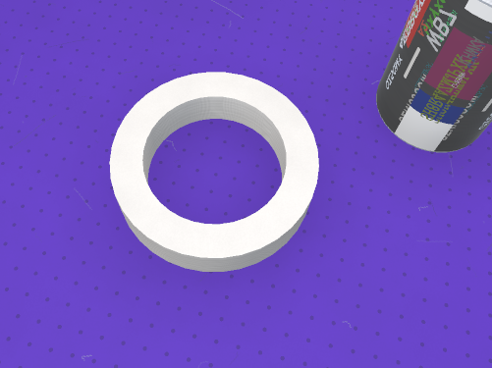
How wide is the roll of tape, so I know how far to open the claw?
Somewhere near 109 mm.

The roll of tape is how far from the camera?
I'd estimate 311 mm.

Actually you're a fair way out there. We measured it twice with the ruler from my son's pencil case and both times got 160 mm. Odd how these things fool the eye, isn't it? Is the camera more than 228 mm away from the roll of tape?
no

